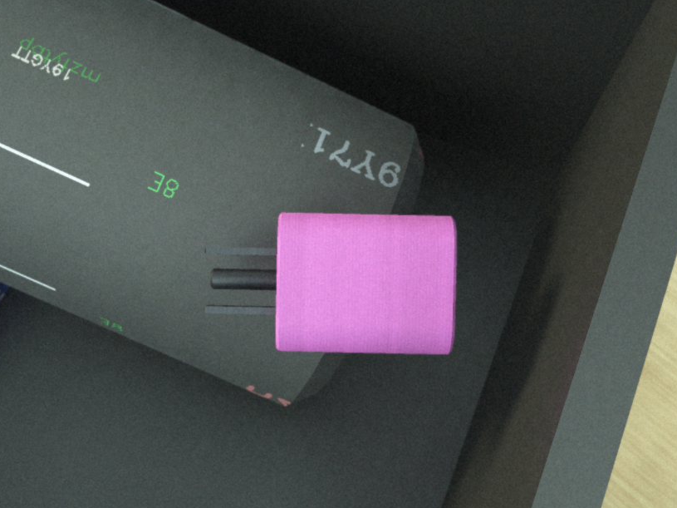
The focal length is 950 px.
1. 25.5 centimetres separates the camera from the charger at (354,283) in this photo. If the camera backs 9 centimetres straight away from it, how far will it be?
It works out to 34.5 centimetres.
